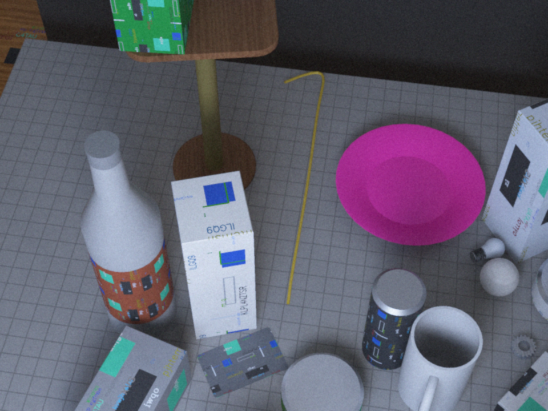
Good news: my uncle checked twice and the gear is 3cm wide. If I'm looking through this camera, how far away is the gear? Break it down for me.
Real span = 3.0 cm (your figure)
Opposite edges: (512, 341), (534, 353)
Span in pixels = √((534 - 512)² + (353 - 341)²) = 25 px
Focal length ≈ 930 px
Depth = focal length · real span / span in pixels = 930 · 3.0 / 25 = 111.6 cm
